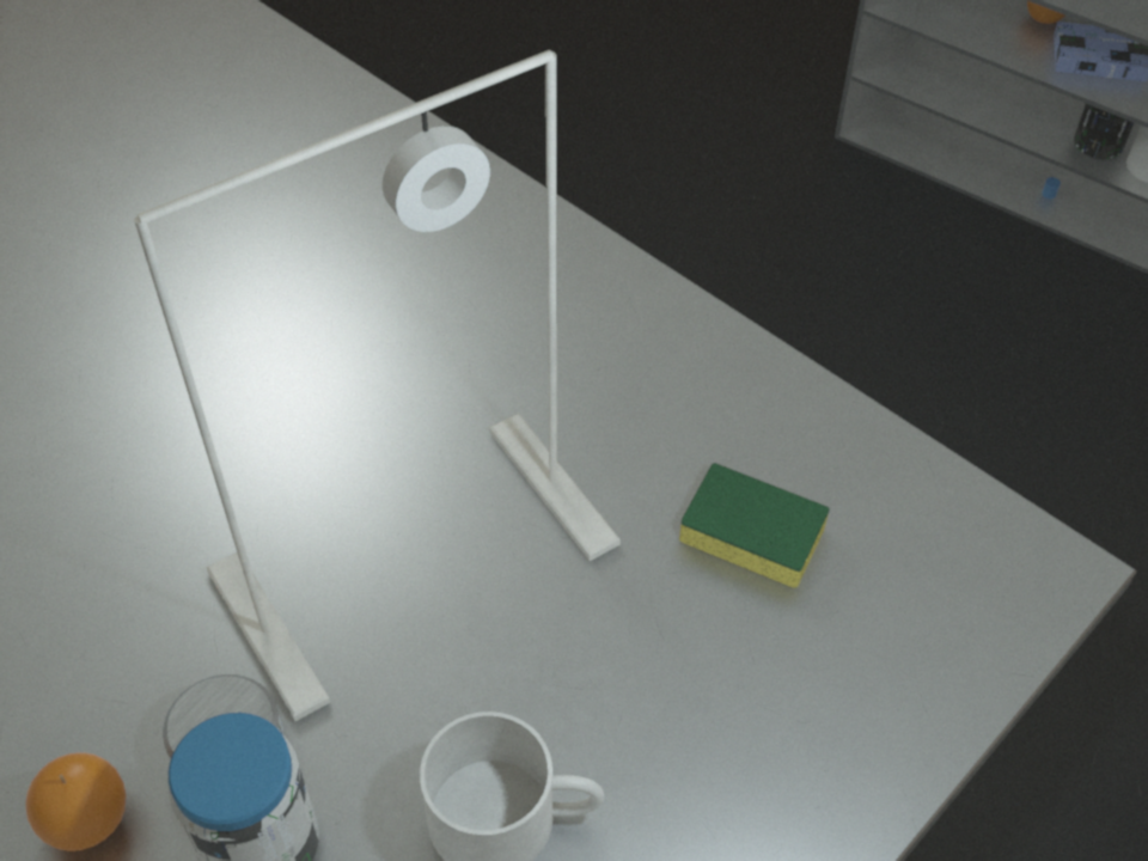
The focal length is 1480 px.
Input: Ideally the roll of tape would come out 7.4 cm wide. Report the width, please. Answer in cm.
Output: About 6.3 cm.
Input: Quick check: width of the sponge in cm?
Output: About 7.3 cm.
